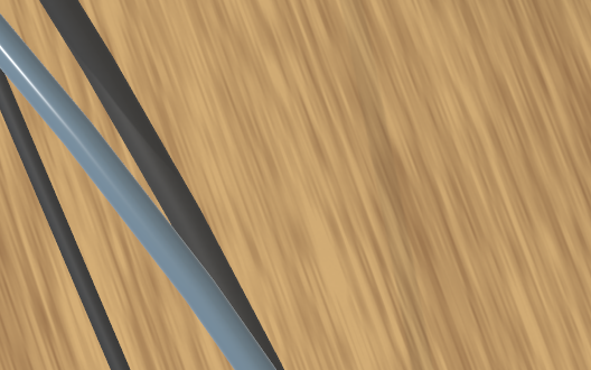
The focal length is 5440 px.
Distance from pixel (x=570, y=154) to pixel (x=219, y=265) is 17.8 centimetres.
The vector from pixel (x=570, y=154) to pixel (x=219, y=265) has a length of 17.8 centimetres.
